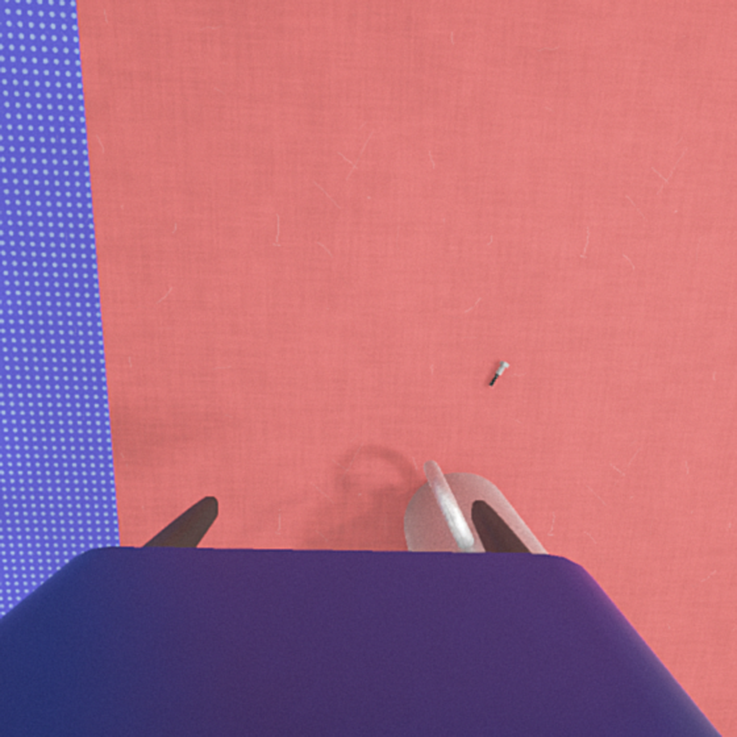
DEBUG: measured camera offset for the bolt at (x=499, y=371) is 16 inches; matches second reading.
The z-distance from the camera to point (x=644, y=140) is 15 inches.
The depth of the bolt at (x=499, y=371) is 16 inches.
